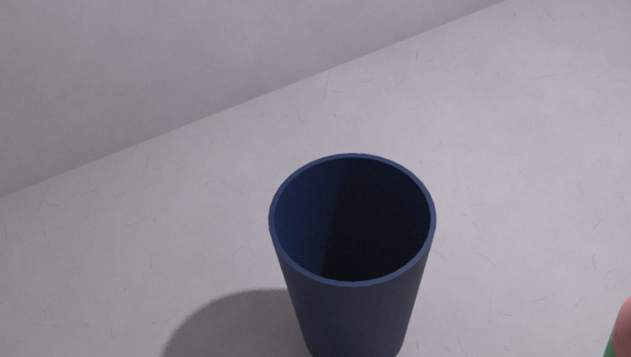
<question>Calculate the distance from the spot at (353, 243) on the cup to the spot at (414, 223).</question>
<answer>2.2 inches</answer>
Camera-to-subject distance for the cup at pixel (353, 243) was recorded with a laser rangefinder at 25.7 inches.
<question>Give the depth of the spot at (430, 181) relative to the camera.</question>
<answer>29.3 inches</answer>
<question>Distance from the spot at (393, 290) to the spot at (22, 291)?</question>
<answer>10.9 inches</answer>
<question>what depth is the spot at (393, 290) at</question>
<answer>22.1 inches</answer>
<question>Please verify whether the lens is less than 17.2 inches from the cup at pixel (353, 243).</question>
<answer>nope</answer>
